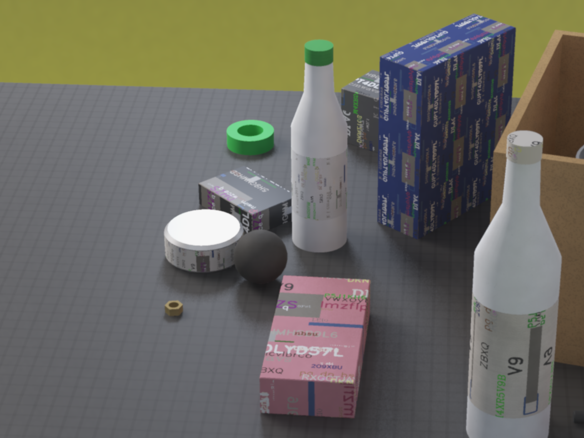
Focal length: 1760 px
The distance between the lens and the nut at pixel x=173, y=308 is 1.8 m.
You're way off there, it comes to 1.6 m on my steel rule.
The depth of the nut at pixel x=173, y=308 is 1.6 m.
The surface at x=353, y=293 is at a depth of 1.6 m.
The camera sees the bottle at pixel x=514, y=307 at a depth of 1.3 m.
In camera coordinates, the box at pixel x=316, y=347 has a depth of 1.5 m.
